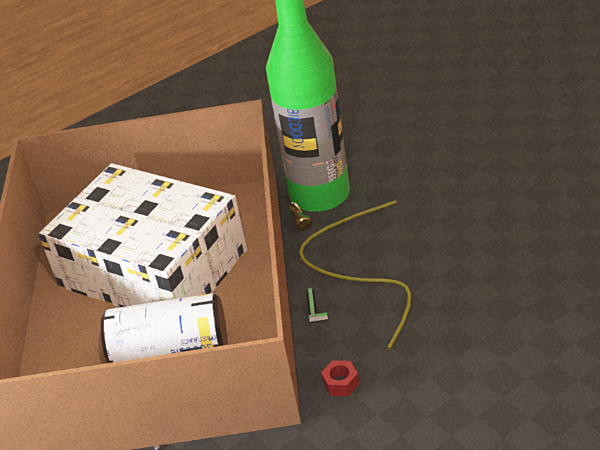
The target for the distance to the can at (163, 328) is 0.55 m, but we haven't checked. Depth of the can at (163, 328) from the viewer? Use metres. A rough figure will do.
1.07
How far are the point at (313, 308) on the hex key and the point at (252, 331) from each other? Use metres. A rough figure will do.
0.07
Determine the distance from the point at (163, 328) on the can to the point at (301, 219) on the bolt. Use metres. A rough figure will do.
0.25
